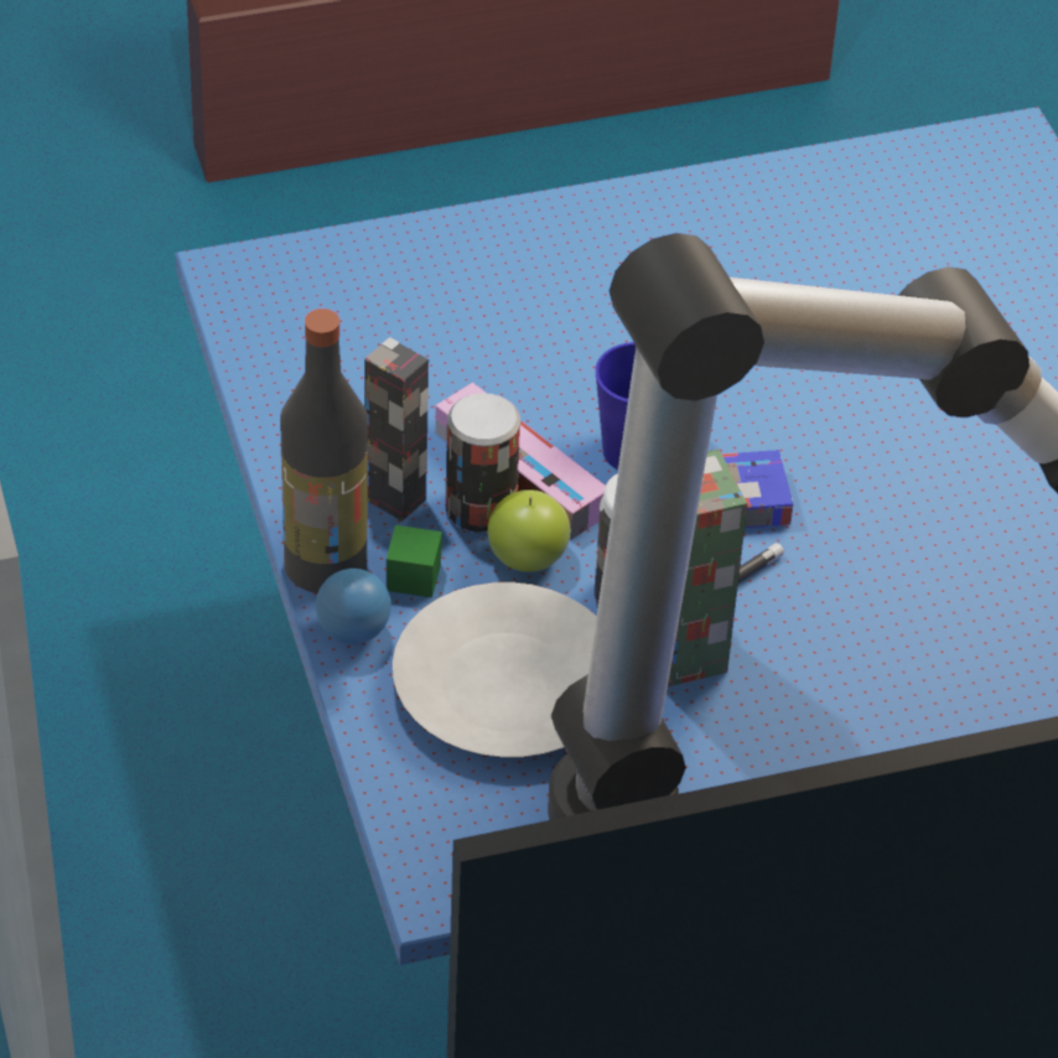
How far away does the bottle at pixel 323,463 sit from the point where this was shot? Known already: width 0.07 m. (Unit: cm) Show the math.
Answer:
Actual size: about 7.0 cm (from the question)
Endpoints: (282, 451), (367, 449)
Apparent size = sqrt((367 - 282)^2 + (451 - 449)^2) = 85 px
Focal length: about 3320 px
Distance from the camera = focal length * actual size / apparent size = 3320 * 7.0 / 85 = 273.4 cm
